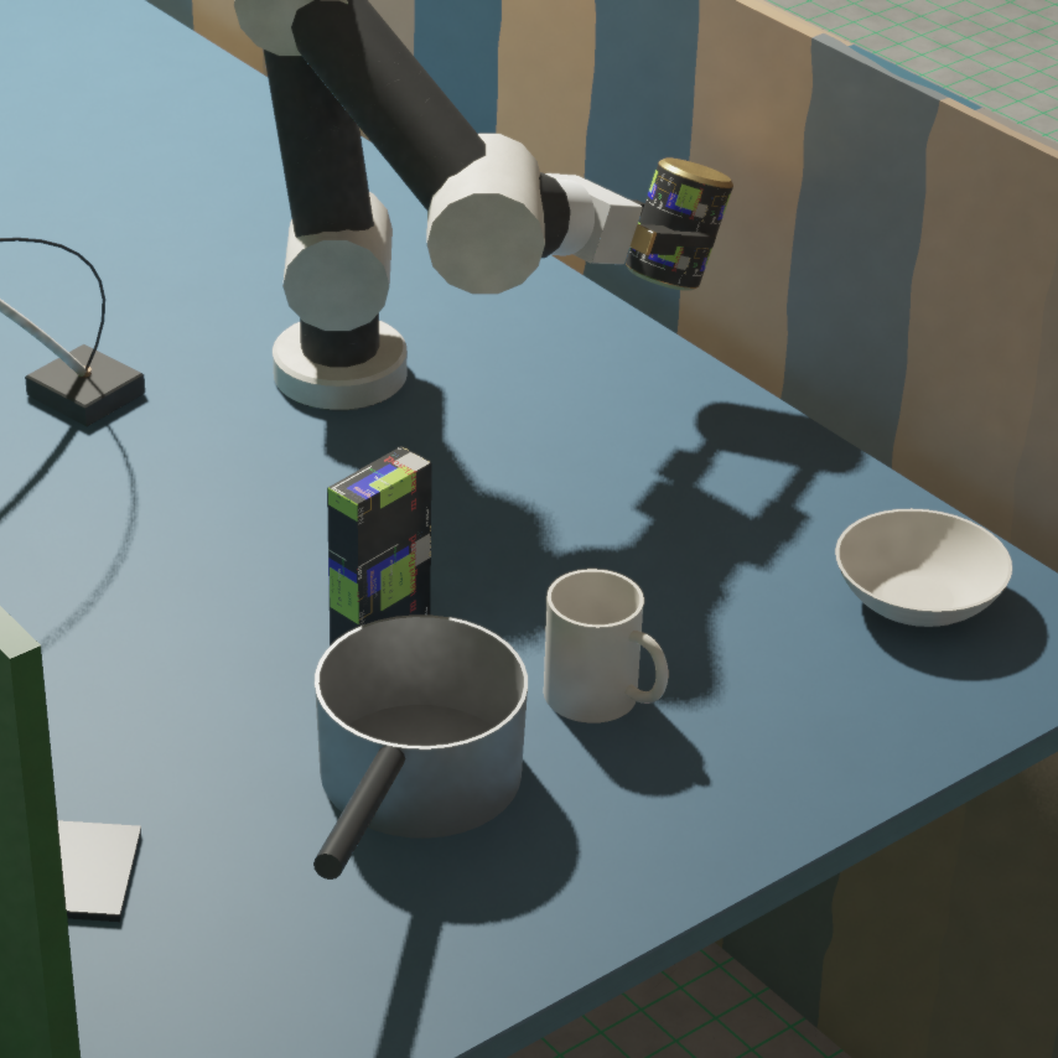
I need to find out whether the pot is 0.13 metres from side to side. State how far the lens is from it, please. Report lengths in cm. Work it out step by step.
Actual span ~ 16.2 cm
Edges: (318, 746), (522, 748)
Span in the image = sqrt((522 - 318)**2 + (748 - 746)**2) = 204 px
Focal length ~ 2710 px
Depth = focal length * actual span / span in the image = 2710 * 16.2 / 204 = 215.2 cm
